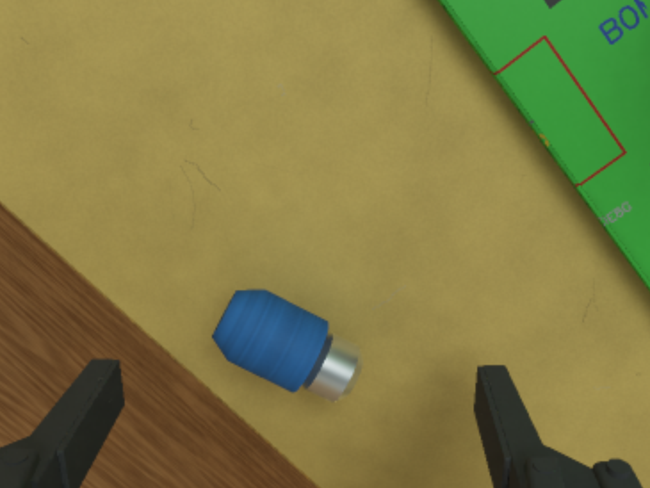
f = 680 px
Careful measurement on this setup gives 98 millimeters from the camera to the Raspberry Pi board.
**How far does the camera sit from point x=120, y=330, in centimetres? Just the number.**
73.8

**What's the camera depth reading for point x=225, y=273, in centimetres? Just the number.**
20.2

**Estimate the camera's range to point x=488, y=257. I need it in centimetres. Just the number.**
19.6

